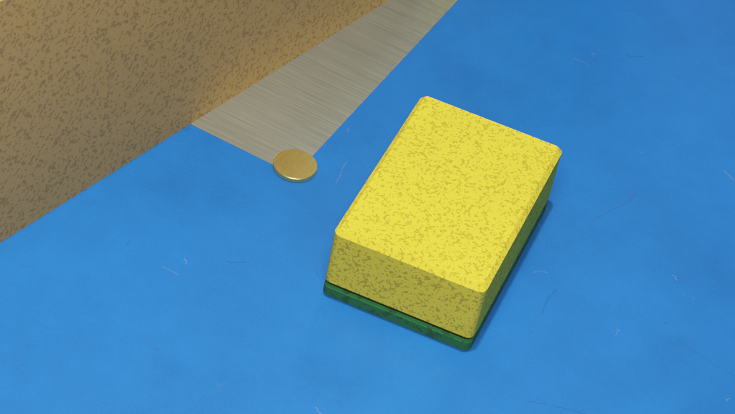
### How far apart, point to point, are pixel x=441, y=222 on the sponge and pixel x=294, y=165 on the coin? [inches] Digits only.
3.4

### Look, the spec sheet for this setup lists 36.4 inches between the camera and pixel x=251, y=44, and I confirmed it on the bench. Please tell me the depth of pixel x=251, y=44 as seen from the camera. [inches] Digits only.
36.4

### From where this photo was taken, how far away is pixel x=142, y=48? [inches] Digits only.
33.8

